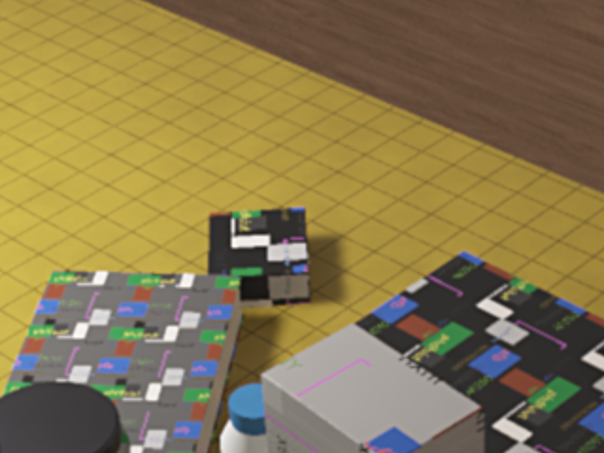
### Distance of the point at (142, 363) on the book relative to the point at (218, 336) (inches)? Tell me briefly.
Approximately 2.1 in.

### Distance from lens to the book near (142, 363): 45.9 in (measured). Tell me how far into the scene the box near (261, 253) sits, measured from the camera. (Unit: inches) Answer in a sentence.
That's 49.9 in.

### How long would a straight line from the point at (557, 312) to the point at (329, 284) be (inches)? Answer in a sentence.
It comes to 6.3 in.

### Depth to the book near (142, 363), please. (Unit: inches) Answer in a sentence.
The depth is 45.9 in.

